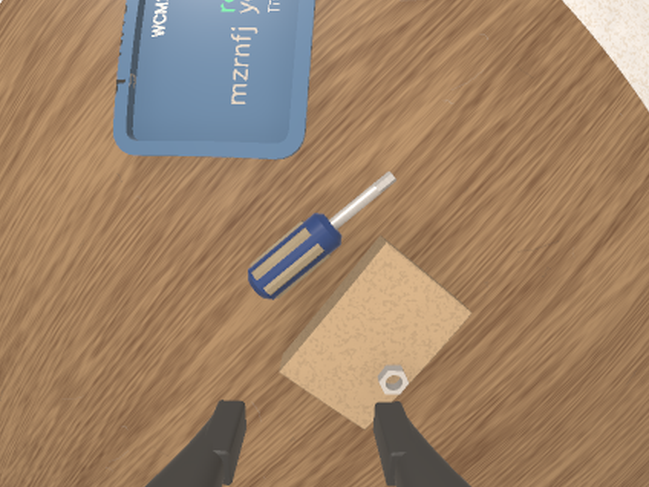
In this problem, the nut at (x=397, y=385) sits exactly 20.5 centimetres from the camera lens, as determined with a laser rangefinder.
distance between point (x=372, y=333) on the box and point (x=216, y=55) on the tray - 15.6 centimetres
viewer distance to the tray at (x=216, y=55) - 20.1 centimetres
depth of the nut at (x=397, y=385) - 20.5 centimetres
